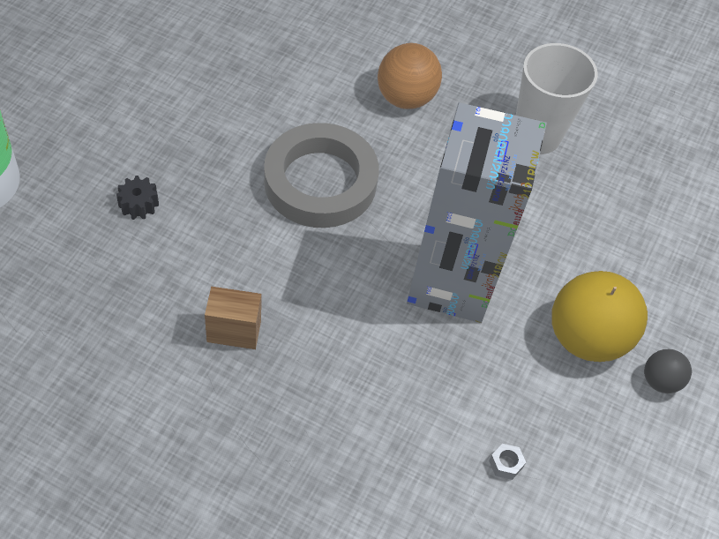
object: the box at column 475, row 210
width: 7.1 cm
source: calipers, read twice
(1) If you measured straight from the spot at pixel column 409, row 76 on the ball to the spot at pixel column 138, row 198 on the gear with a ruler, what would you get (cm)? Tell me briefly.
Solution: It comes to 30 cm.
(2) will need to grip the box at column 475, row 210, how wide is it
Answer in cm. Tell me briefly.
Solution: That's given as 7.1 cm.
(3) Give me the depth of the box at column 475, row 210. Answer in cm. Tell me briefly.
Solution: The depth is 82.8 cm.
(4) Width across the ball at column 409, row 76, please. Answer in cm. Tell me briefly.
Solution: 6.4 cm
